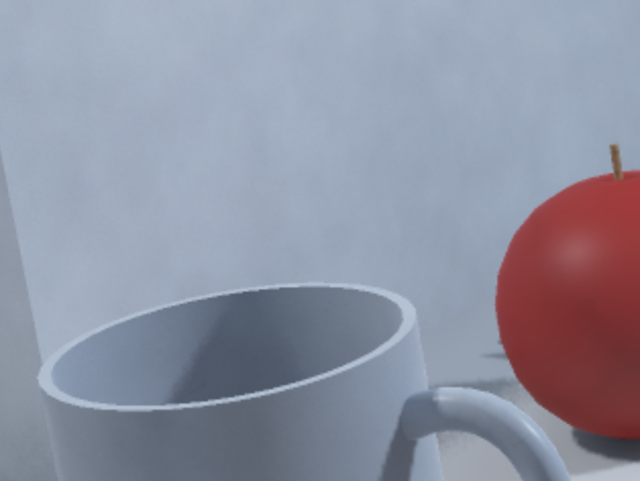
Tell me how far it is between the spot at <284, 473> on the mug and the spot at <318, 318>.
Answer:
3.2 inches
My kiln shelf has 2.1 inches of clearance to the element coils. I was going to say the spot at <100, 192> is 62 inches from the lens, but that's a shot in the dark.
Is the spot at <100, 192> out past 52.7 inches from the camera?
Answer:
no
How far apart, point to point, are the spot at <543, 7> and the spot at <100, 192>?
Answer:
9.5 inches
